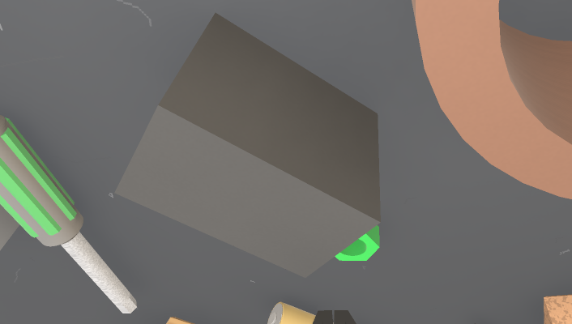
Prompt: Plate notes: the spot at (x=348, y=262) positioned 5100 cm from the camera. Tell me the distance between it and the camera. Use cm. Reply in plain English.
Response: It looks closer to 19.2 cm, so I'd double-check that 5100 cm.

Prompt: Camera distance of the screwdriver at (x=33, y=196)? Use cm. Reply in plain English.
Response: I'd say 16.4 cm.

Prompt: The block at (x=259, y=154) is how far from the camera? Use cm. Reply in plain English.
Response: About 9.4 cm.

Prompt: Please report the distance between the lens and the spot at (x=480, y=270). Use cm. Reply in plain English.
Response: I'd say 18.3 cm.

